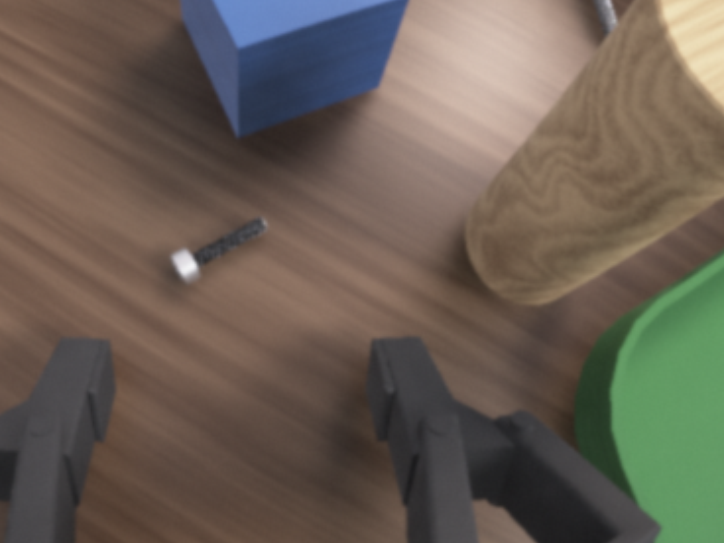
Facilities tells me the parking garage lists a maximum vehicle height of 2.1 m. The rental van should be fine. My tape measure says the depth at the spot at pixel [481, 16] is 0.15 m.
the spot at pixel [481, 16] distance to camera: 0.15 m
